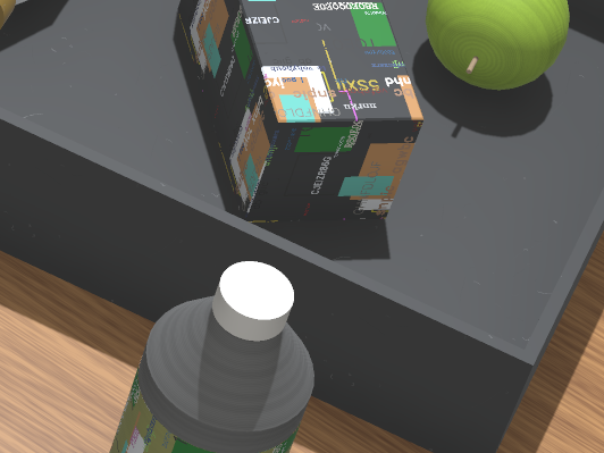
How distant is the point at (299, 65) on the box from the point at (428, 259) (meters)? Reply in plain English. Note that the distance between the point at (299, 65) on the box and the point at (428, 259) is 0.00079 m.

That 0.00079 m doesn't fit this picture. I'd estimate 0.1 m.

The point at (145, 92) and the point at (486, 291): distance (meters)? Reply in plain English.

I'd say 0.2 m.

